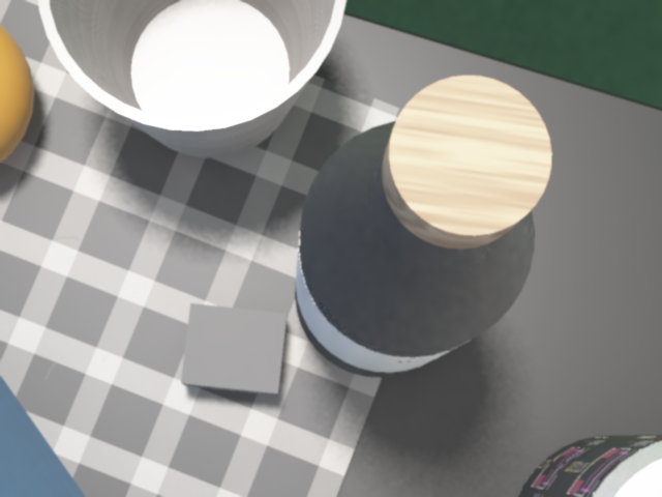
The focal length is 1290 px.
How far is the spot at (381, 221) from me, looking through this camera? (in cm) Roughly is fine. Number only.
27
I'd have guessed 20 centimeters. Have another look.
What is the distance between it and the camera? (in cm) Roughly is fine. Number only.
27
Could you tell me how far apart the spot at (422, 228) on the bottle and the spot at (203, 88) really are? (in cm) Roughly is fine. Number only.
24
